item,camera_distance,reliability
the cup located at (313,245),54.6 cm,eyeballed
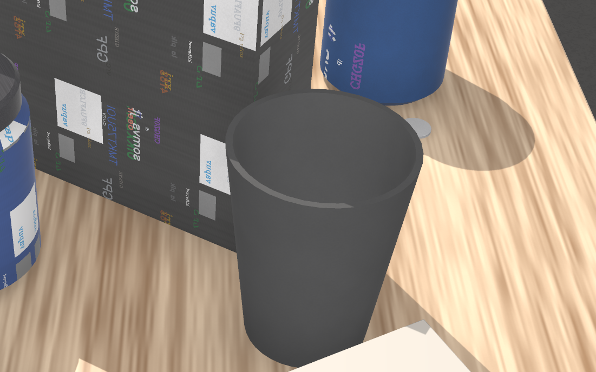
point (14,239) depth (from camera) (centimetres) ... 53.4
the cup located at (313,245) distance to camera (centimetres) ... 46.8
